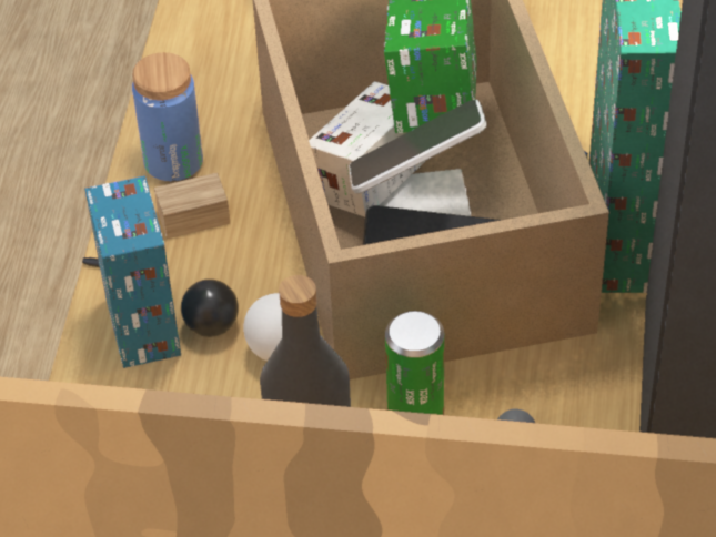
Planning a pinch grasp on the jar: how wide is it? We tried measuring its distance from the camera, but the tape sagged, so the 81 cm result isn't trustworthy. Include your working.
Depth ≈ 208.5 cm
Endpoints: (136, 121), (197, 112)
Size in pixels = √((197 - 136)² + (121 - 112)²) = 62 px
Focal length ≈ 2060 px
Actual size = depth × size in pixels / focal length = 208.5 × 62 / 2060 = 6.3 cm
